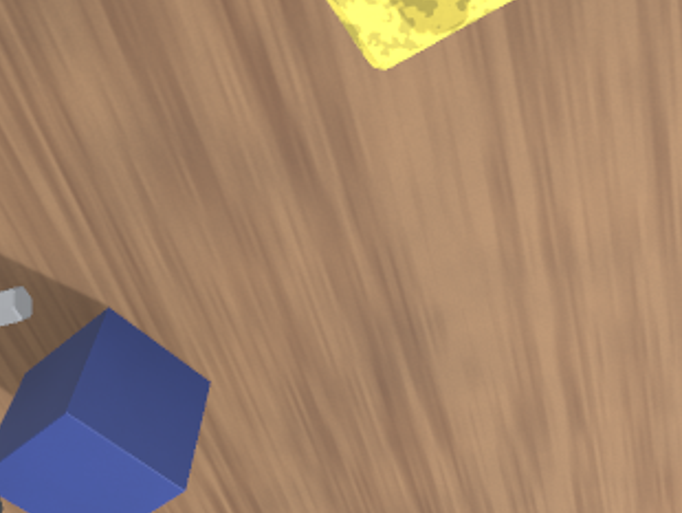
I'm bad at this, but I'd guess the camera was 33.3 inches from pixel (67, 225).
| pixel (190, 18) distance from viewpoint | 7.1 inches |
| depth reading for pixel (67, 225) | 8.5 inches |
